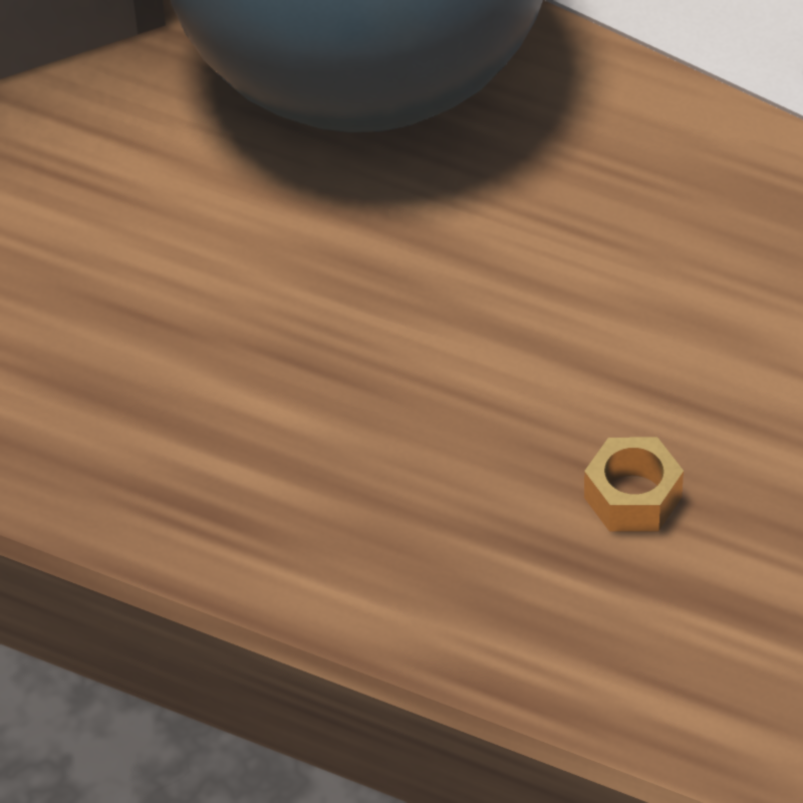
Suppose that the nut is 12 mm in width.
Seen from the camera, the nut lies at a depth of 413 mm.
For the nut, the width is 12 mm.
